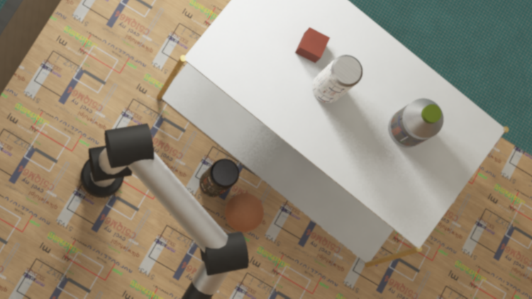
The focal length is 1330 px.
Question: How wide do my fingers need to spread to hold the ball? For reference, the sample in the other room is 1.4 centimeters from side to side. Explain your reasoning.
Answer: Depth ≈ 244.7 cm
Endpoints: (230, 198), (257, 225)
Size in pixels = √((257 - 230)² + (225 - 198)²) = 38 px
Real size = depth × size in pixels / focal length = 244.7 × 38 / 1330 = 7.0 cm
